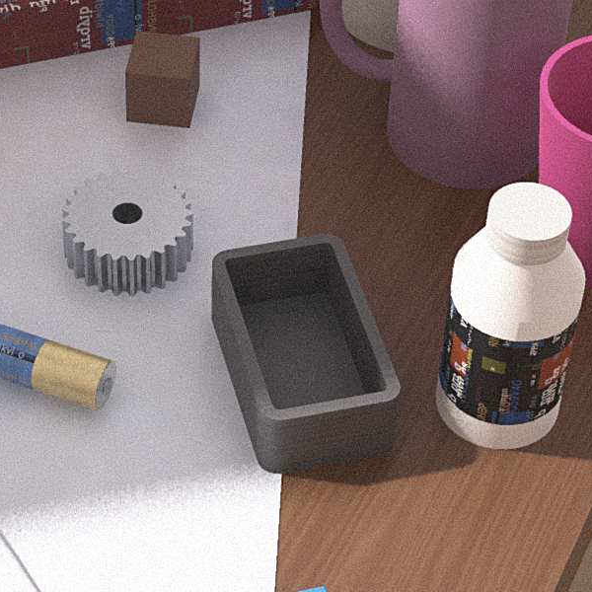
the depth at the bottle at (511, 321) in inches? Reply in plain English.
The distance between the lens and the bottle at (511, 321) is 29.1 in.
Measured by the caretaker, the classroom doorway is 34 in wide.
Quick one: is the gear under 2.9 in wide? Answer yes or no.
Yes.
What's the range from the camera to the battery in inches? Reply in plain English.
The depth of the battery is 31.4 in.
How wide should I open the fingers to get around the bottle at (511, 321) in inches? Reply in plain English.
Measured across, the bottle at (511, 321) comes to 1.9 in.
